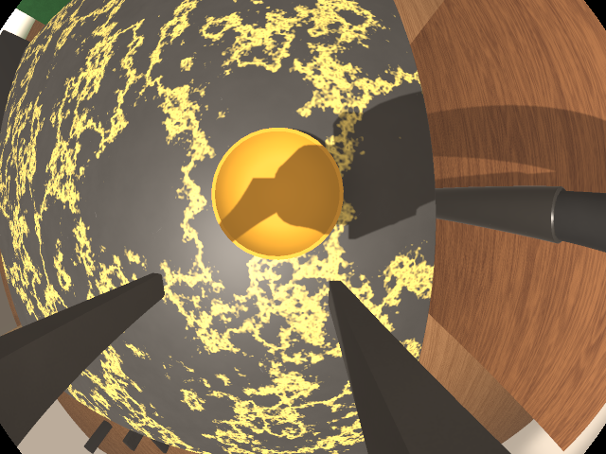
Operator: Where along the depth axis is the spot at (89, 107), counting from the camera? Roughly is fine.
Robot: ~17 centimetres
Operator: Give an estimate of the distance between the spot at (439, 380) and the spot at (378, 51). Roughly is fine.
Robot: ~174 centimetres
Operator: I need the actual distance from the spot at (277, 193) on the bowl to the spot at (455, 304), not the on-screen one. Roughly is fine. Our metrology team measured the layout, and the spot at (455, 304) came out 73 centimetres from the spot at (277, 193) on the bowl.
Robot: 73 centimetres
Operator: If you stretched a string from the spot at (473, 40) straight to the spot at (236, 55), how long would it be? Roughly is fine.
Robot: ~64 centimetres
